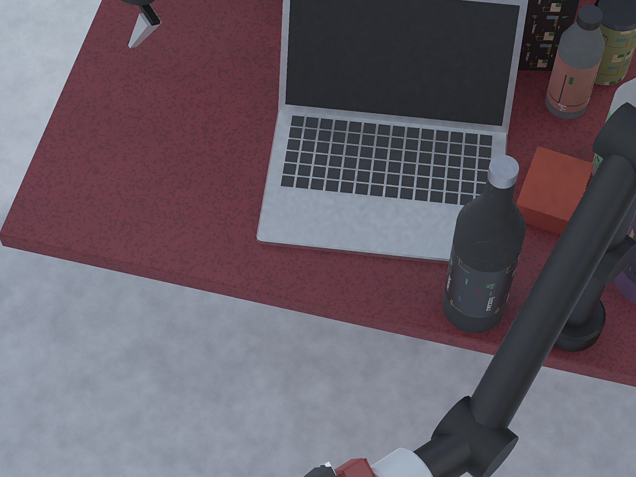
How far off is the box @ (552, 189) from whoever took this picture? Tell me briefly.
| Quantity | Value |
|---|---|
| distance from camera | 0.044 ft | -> Roughly 5.2 ft. The 0.044 ft figure must have the wrong number or unit.
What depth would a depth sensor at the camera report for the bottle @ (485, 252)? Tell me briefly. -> Maybe 4.5 ft.
